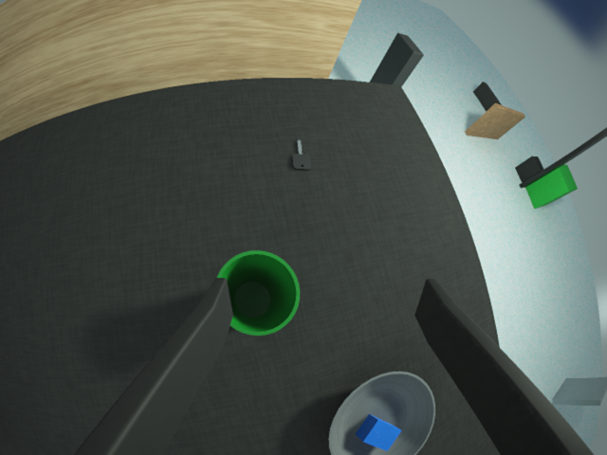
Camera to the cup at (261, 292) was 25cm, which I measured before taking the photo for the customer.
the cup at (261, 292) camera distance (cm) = 25
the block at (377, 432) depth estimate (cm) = 20
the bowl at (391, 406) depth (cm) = 24
